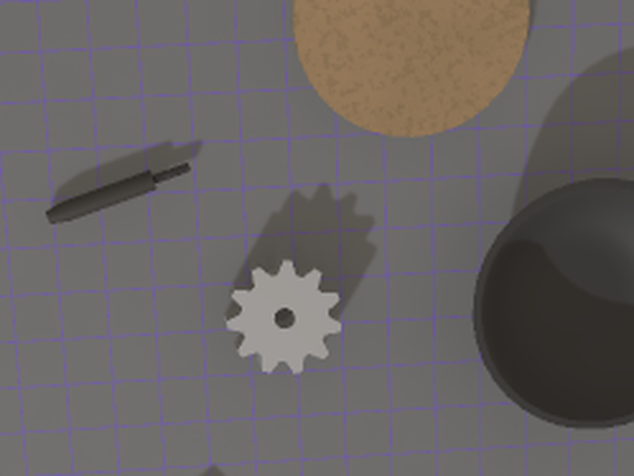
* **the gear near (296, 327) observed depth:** 14.6 inches
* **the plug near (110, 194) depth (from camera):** 14.3 inches
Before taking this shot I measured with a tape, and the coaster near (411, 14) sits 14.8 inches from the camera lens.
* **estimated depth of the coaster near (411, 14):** 14.8 inches
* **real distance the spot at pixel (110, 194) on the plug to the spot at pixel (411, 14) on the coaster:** 5 inches
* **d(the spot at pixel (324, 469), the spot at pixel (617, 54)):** 7.5 inches
